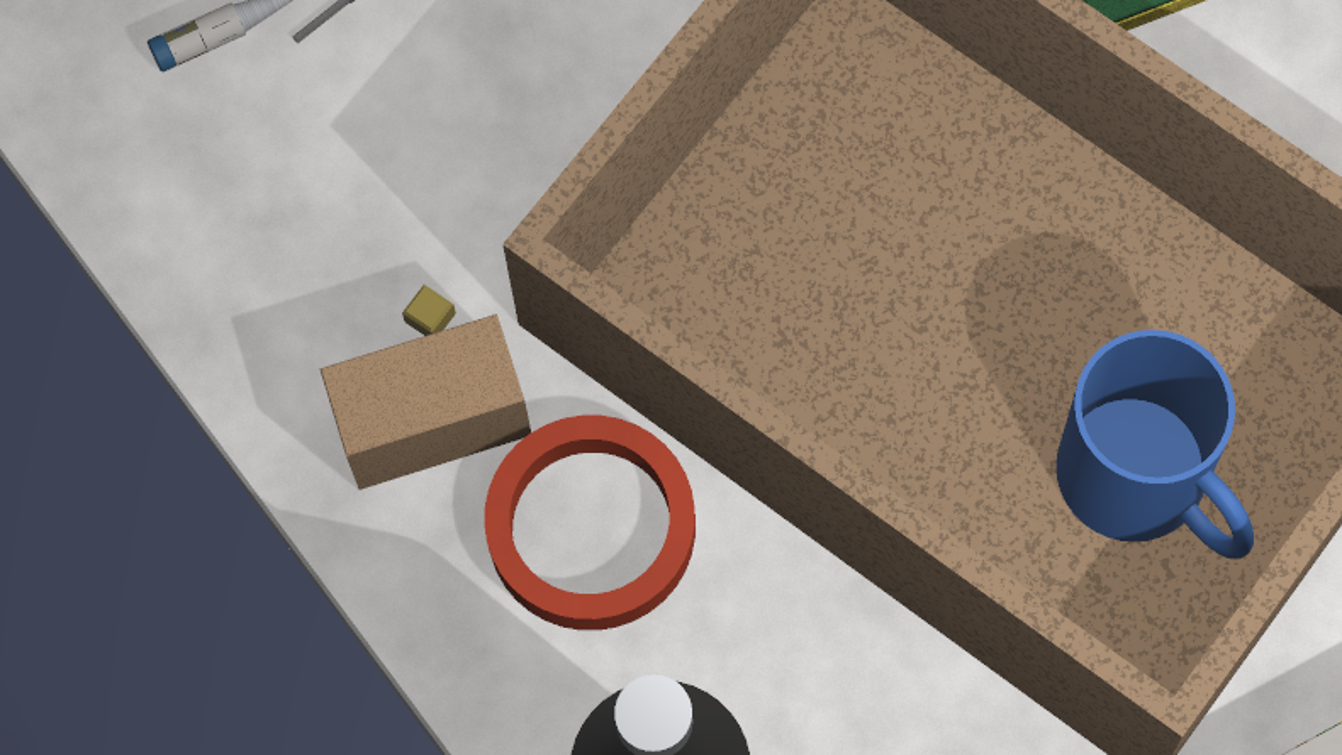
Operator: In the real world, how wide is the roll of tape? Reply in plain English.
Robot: I'd say 0.3 feet.
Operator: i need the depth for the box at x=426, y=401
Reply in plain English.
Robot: Approximately 5.5 feet.
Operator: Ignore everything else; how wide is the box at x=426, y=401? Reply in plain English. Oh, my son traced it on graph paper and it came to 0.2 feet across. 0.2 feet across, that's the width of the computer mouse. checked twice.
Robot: 0.2 feet
